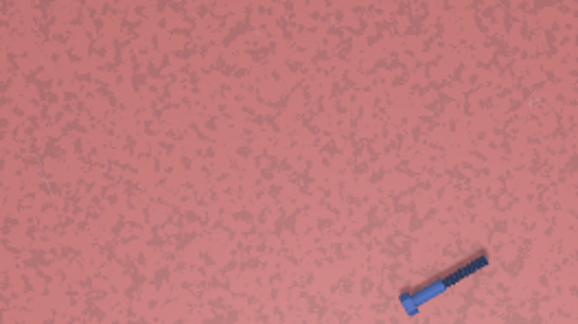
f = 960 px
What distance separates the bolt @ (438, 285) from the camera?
roughly 40.8 cm
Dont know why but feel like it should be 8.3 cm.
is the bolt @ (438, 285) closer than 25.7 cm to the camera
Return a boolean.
false
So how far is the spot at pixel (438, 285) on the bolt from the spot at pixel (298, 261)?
roughly 6.2 cm
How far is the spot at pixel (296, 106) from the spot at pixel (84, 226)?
roughly 10.6 cm
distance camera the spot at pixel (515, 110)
roughly 41.3 cm
